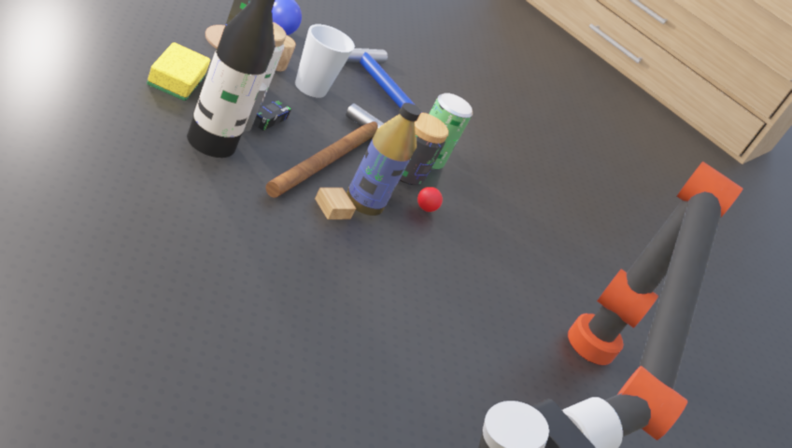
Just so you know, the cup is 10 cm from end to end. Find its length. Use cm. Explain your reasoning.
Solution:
True span = 10.0 cm (from the question)
There's nothing to calculate: the length is 10.0 cm.
